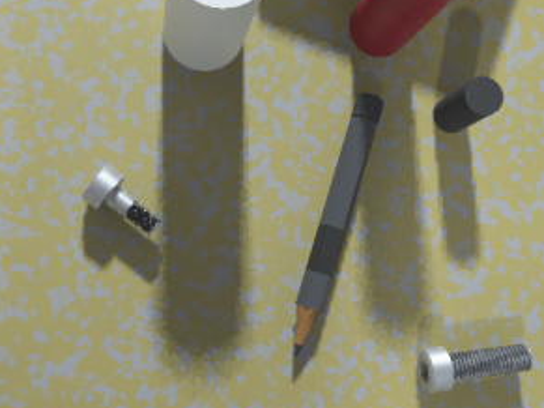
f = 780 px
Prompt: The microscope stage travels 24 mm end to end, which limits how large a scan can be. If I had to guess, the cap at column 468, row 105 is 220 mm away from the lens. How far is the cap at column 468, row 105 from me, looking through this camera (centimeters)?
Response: about 27.5 centimetres

